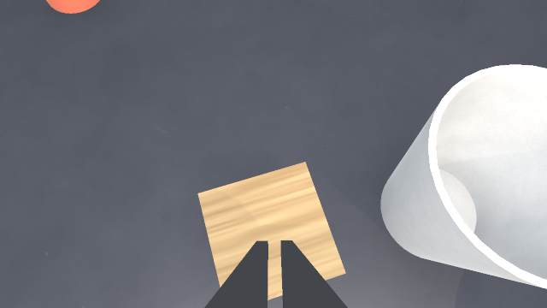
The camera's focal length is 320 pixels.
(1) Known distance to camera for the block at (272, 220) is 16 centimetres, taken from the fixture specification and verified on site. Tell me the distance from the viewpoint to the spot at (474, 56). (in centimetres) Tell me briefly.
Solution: The depth of the spot at (474, 56) is 26.6 centimetres.
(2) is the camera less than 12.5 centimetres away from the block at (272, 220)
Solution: No
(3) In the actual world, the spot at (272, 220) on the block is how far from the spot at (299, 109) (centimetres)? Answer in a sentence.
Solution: The straight-line distance between the spot at (272, 220) on the block and the spot at (299, 109) is 11.1 centimetres.
